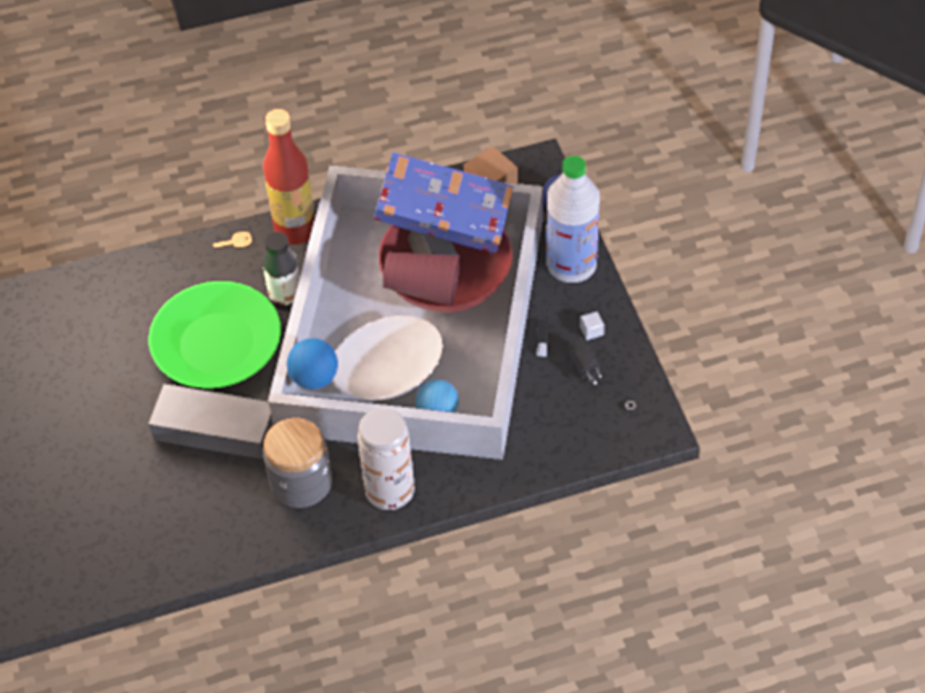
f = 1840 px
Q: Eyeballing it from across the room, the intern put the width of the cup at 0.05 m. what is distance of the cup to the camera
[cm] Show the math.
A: Real size: about 5.3 cm
Edges: (417, 296), (423, 256)
Size in pixels = sqrt((423 - 417)^2 + (296 - 256)^2) = 40 px
Depth = focal length * real size / size in pixels = 1840 * 5.3 / 40 = 243.8 cm
